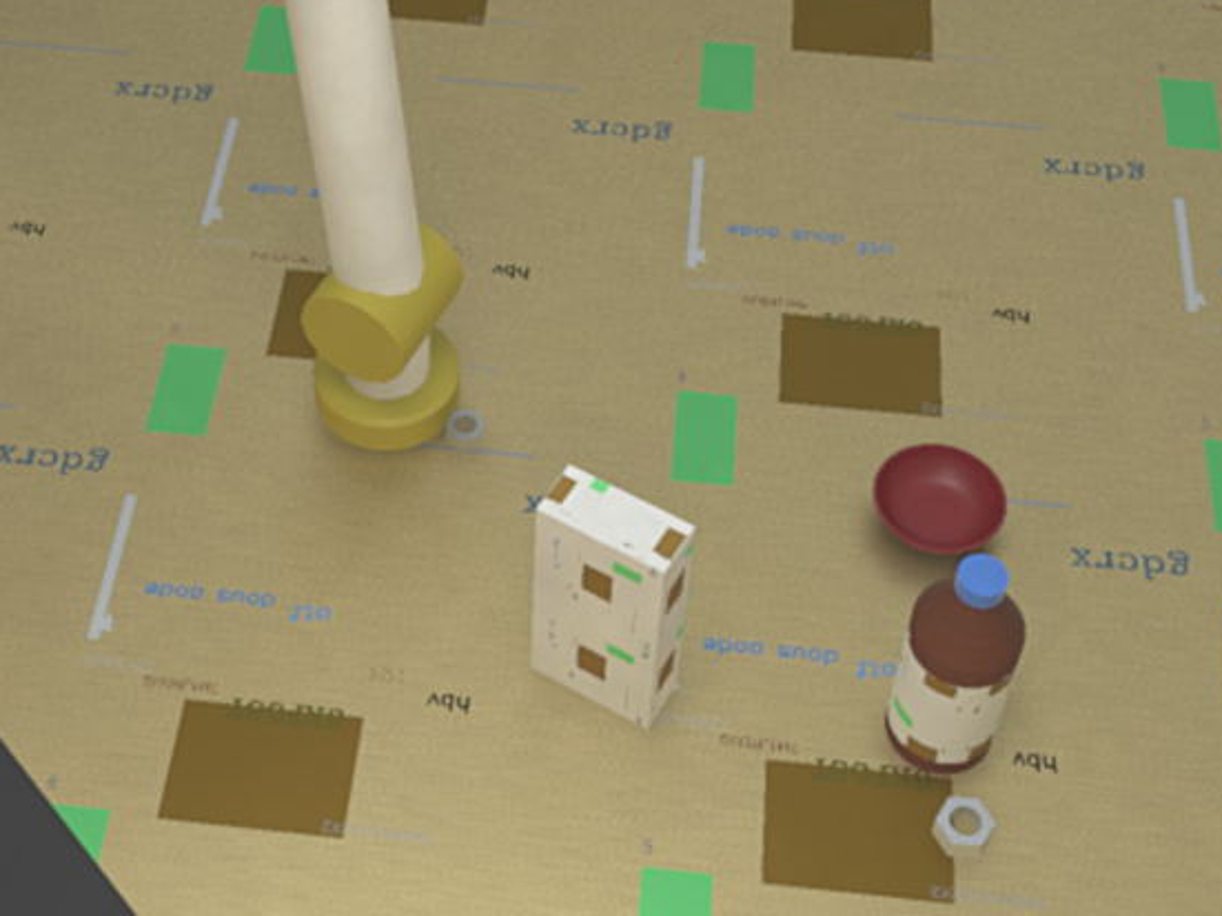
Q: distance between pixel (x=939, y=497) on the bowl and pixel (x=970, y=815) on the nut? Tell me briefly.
Approximately 0.25 m.
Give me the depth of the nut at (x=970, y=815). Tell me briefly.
Approximately 1.42 m.
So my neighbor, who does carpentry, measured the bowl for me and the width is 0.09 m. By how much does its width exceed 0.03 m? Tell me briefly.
It works out to 0.06 m.
